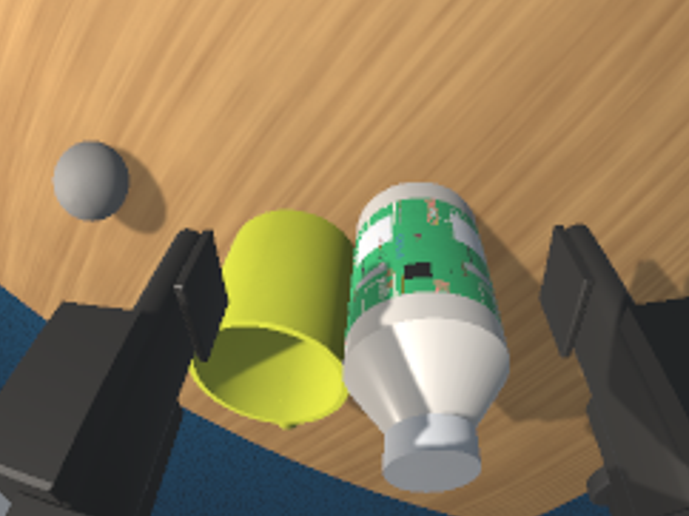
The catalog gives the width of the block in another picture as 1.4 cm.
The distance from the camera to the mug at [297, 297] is 19.6 cm.
